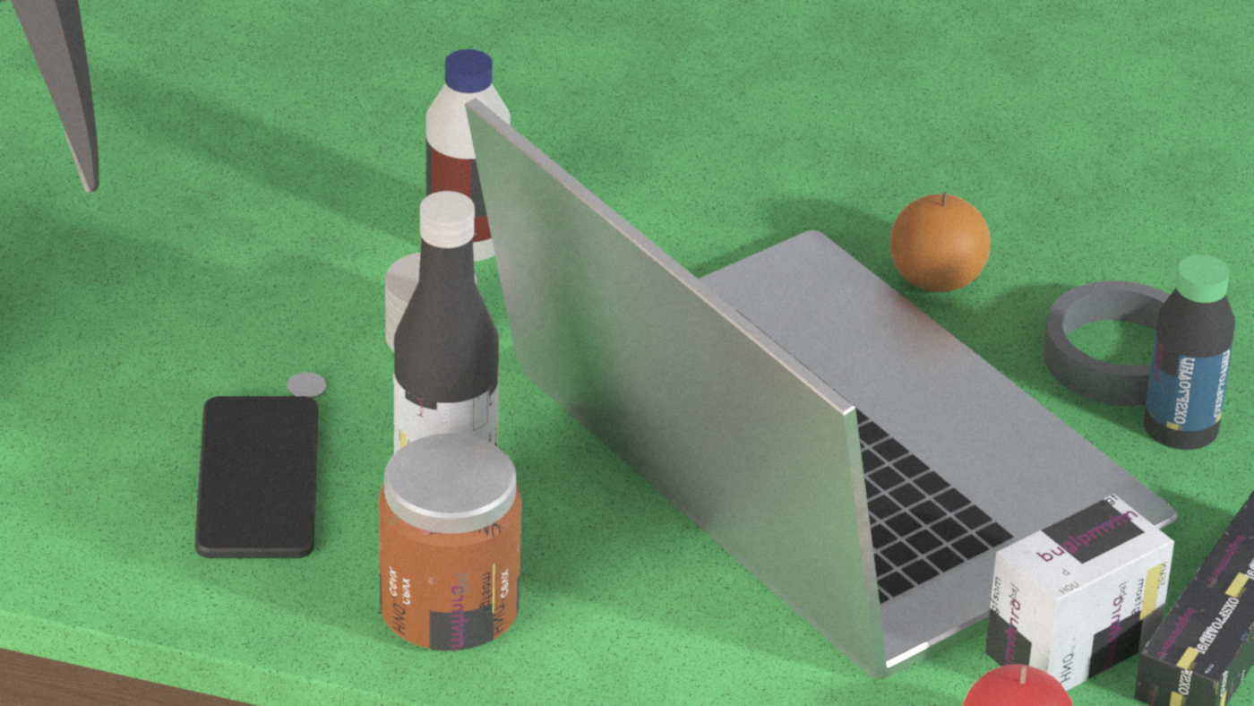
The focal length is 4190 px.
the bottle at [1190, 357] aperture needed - 0.05 m
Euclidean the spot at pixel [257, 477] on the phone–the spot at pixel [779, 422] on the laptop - 0.36 m
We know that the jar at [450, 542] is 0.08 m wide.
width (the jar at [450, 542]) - 0.08 m
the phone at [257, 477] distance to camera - 2.53 m
